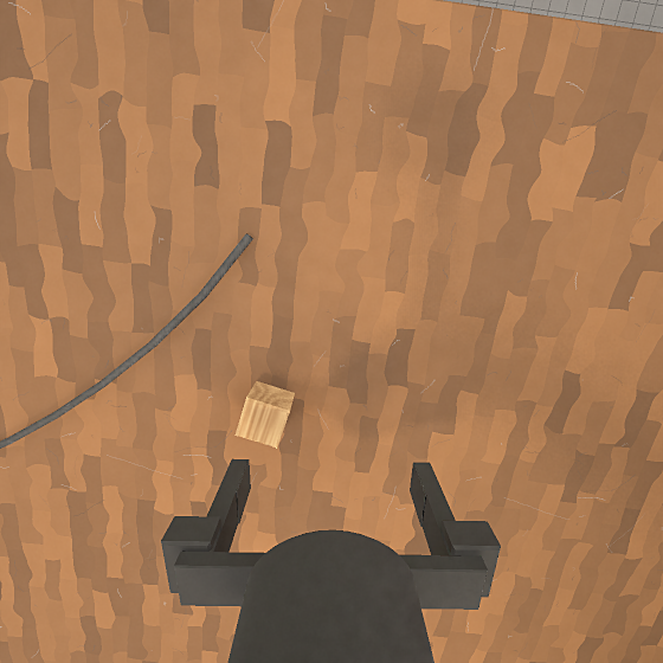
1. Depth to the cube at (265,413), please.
184 millimeters
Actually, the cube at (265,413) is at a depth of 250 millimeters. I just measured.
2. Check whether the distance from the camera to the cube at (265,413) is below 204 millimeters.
no
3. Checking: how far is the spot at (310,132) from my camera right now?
233 millimeters
